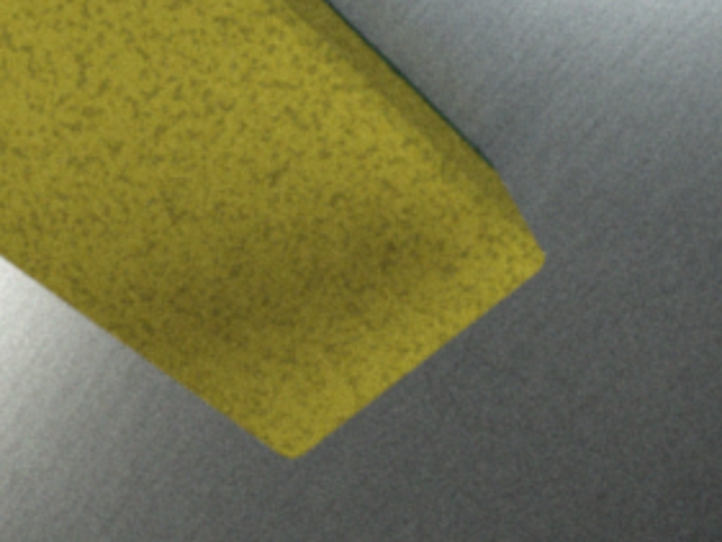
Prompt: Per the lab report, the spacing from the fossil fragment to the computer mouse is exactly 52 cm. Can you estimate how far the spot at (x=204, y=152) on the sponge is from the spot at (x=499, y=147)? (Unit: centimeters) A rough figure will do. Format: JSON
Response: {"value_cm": 8}

